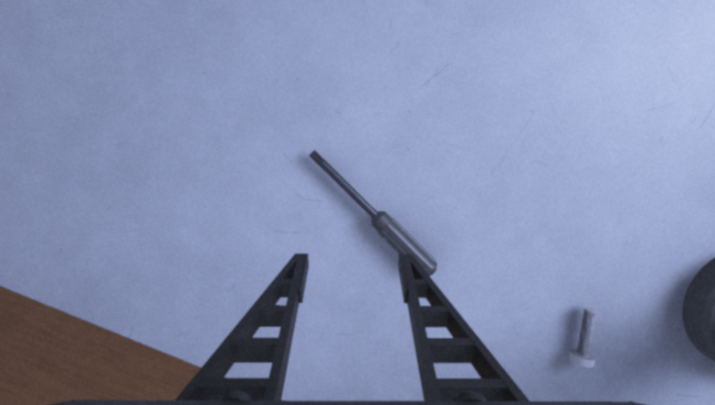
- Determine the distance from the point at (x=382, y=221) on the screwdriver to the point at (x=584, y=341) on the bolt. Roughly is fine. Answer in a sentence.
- The vector from the point at (x=382, y=221) on the screwdriver to the point at (x=584, y=341) on the bolt has a length of 16 centimeters.
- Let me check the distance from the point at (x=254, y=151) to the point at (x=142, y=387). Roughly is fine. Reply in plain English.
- Straight-line distance, the point at (x=254, y=151) to the point at (x=142, y=387): 99 centimeters.
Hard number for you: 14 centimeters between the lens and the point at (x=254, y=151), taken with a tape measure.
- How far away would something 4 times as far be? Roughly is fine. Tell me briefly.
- That comes to 56 centimeters.
